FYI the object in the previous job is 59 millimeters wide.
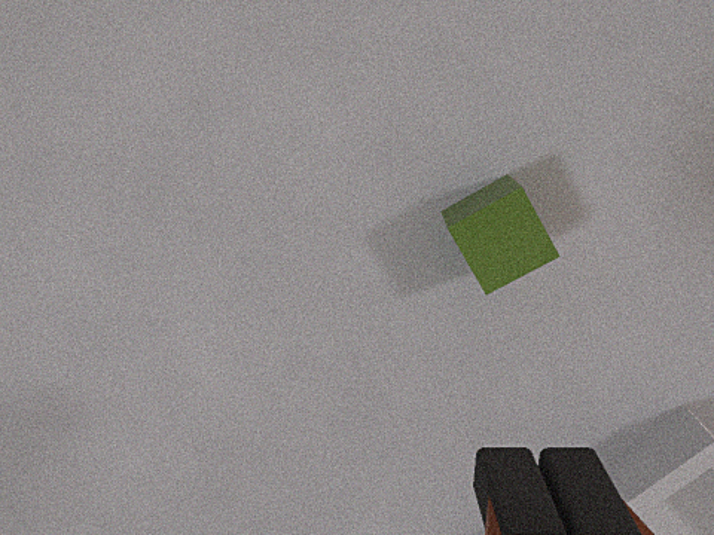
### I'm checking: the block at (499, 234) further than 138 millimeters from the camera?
Yes.

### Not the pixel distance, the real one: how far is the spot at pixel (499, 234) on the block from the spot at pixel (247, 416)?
Approximately 116 millimeters.

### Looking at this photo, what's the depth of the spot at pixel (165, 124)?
Approximately 225 millimeters.

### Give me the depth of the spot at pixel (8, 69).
Approximately 222 millimeters.

